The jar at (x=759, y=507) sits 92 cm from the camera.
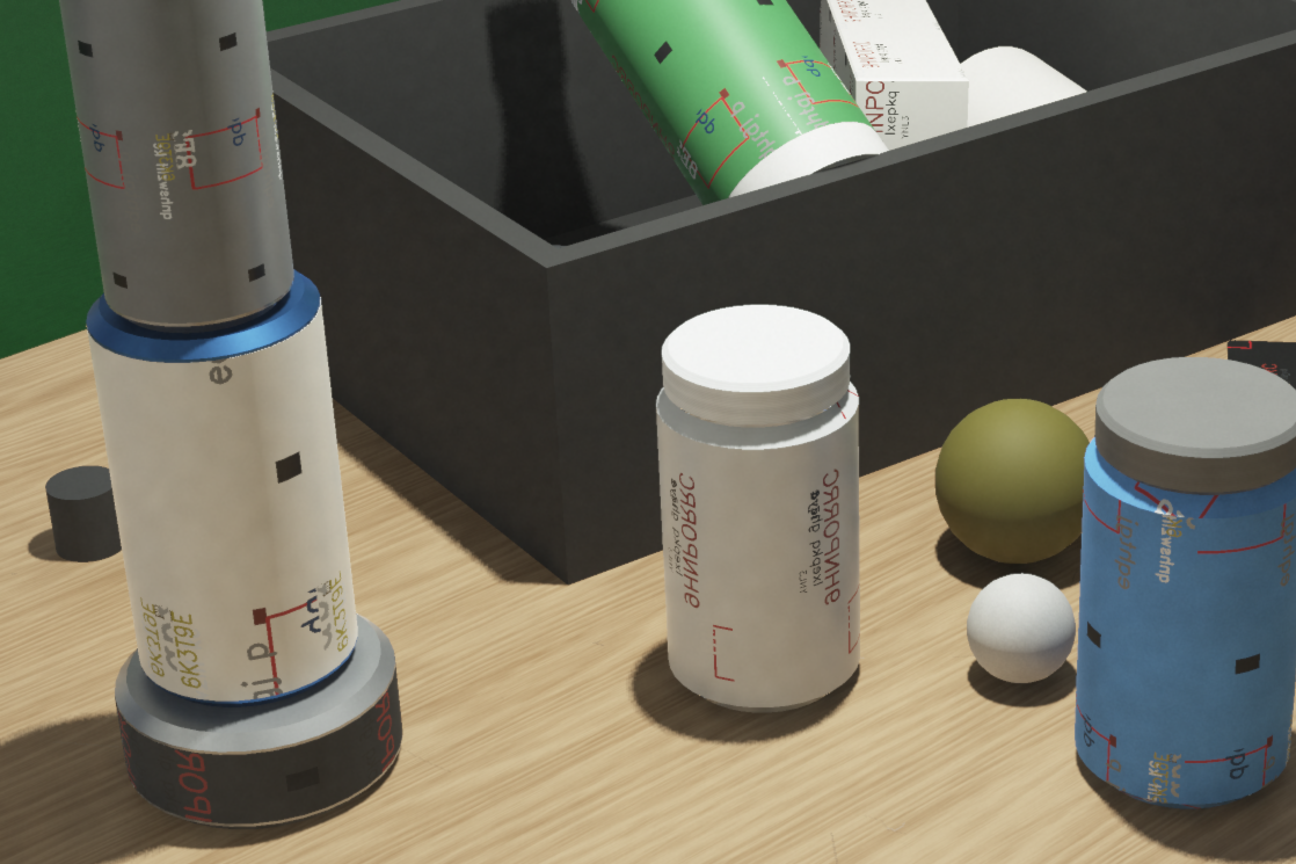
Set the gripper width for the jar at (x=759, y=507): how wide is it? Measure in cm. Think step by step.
Distance = 92.0 cm (your figure)
Edge pixels: (660, 509), (858, 508)
Size in the image = √((858 − 660)² + (509 − 508)²) = 198 px
Focal length ≈ 2740 px
Actual size = distance × size in the image / focal length = 92.0 × 198 / 2740 = 6.6 cm
